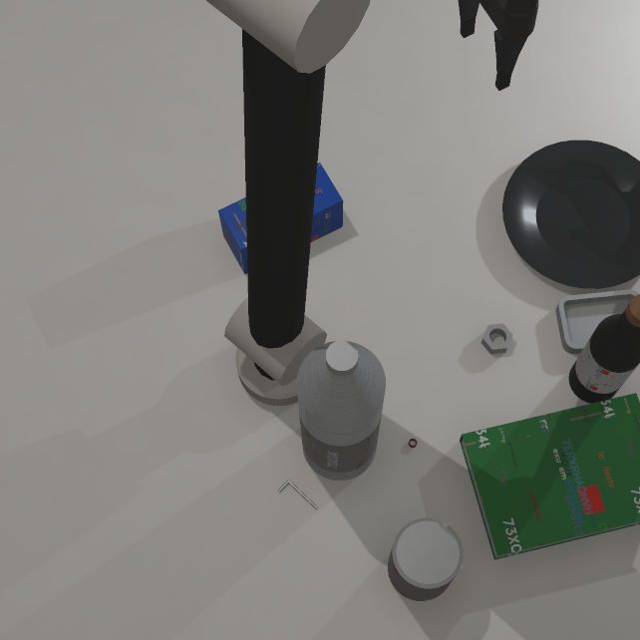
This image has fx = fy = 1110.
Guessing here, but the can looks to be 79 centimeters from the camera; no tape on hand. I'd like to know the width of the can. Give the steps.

Distance from the camera ≈ 115.5 cm
Edges: (393, 544), (455, 575)
Size in the image = √((455 − 393)² + (575 − 544)²) = 69 px
Real size = distance from the camera × size in the image / focal length = 115.5 × 69 / 1110 = 7.2 cm
